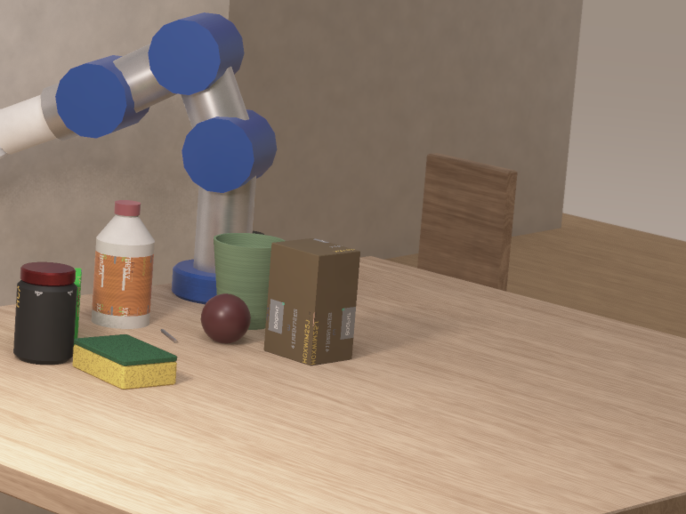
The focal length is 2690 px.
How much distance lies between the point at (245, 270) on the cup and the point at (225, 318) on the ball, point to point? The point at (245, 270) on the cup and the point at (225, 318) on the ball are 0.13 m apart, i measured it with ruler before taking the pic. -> 0.13 m
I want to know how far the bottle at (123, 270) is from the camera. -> 3.98 m
